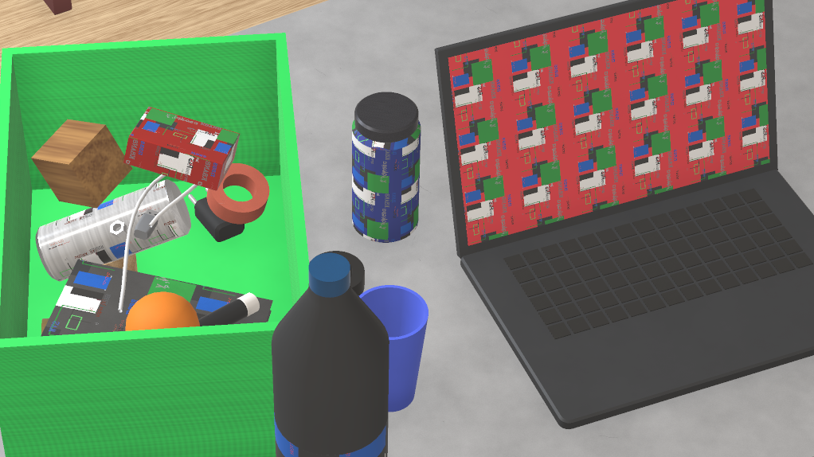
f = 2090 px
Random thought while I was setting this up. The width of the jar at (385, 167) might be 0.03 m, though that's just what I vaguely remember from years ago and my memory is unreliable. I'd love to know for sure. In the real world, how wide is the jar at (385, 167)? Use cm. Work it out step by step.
Depth ≈ 191.7 cm
Opposite edges: (352, 167), (419, 167)
Apparent size = 419 − 352 = 67 px
Actual size = depth × apparent size ÷ focal length = 191.7 × 67 ÷ 2090 = 6.1 cm
